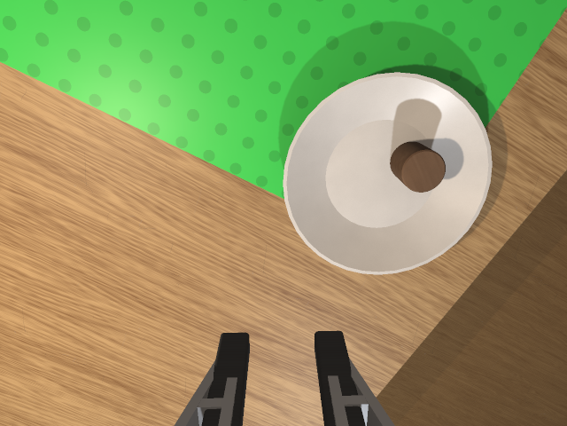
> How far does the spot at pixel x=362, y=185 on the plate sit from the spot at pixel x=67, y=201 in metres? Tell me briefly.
Somewhere around 0.264 m.
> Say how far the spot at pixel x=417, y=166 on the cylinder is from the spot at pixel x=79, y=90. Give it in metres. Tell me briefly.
~0.277 m
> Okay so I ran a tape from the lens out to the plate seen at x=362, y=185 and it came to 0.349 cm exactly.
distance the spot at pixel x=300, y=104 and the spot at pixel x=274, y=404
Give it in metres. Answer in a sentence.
I'd say 0.324 m.
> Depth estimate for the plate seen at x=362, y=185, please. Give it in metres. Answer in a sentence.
0.349 cm can't be right. It looks like about 0.349 m.
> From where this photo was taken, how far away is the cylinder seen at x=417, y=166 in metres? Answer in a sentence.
It's roughly 0.306 m from the lens.
